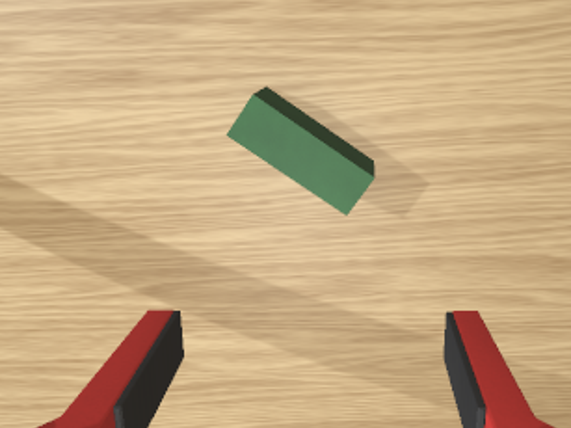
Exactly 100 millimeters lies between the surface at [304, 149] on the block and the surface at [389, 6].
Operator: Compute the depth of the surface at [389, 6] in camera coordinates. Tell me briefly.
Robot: The camera is separated from the surface at [389, 6] by 294 millimeters.
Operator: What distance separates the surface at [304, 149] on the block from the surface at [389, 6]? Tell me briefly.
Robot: From the surface at [304, 149] on the block to the surface at [389, 6] it is 100 millimeters.
